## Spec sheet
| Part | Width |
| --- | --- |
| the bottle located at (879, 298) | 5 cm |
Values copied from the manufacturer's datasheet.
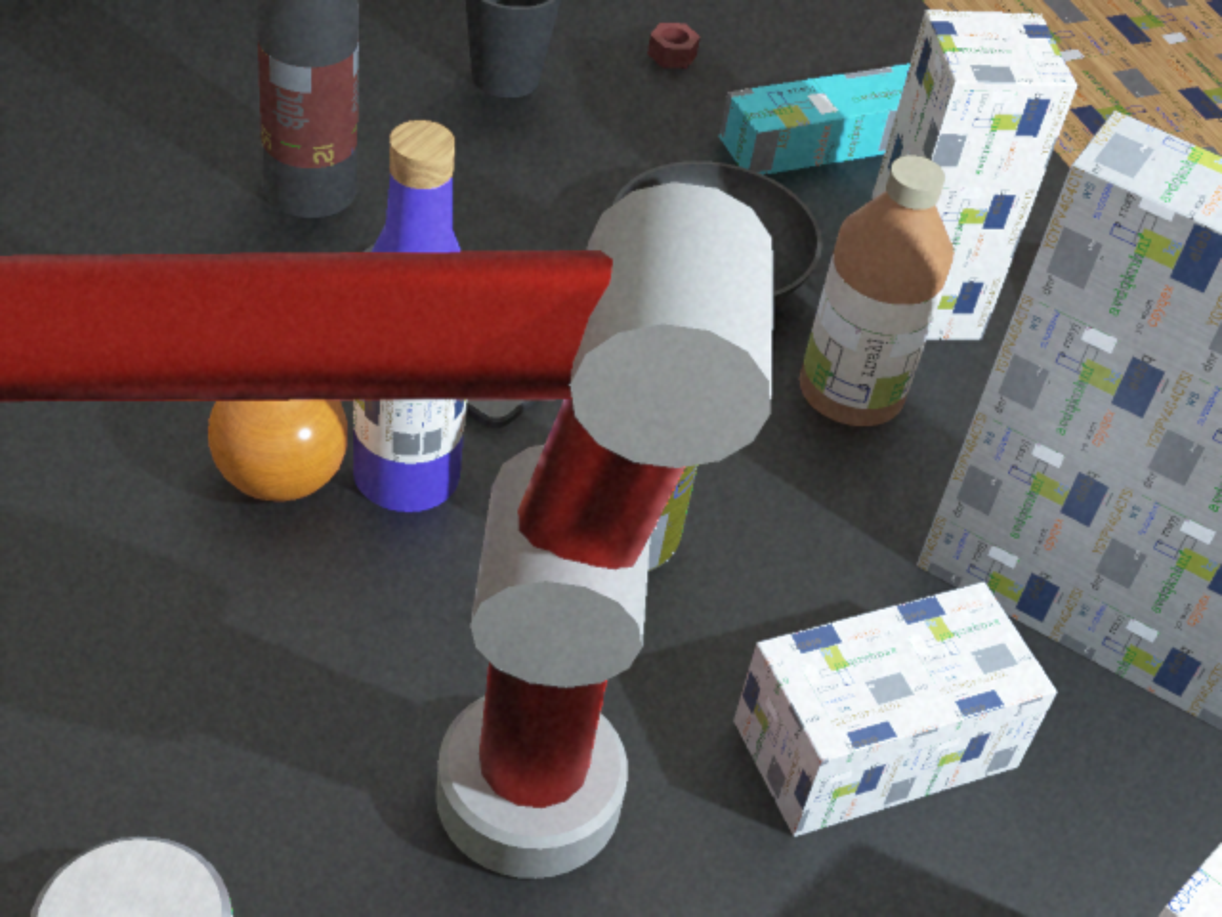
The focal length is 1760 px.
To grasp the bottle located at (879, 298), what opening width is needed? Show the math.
Real span ≈ 5.0 cm (from the question)
There's nothing to calculate: the width is 5.0 cm.
